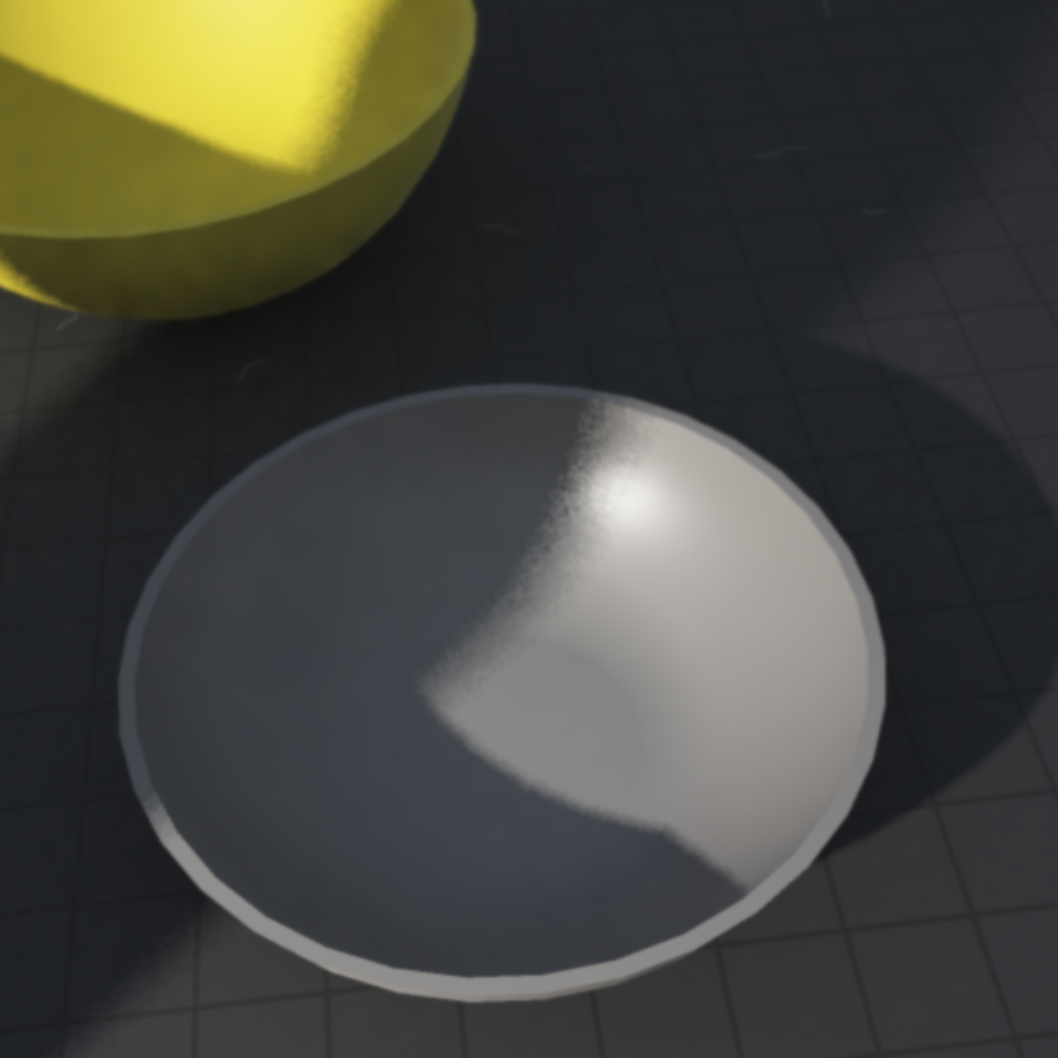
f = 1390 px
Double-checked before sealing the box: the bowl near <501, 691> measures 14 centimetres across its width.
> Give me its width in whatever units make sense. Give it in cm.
14 centimetres.
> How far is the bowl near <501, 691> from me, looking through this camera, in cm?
30 centimetres.
